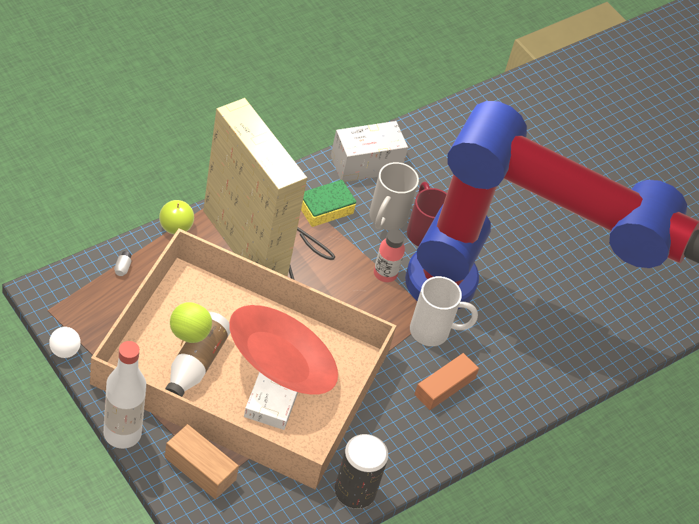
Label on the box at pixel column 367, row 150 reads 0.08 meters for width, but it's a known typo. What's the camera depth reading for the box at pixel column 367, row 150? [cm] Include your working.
True size ≈ 9.4 cm
Edges: (365, 126), (373, 177)
Size in the image = √((373 - 365)² + (177 - 126)²) = 52 px
Focal length ≈ 1670 px
Depth = focal length · true size / size in the image = 1670 · 9.4 / 52 = 301.9 cm
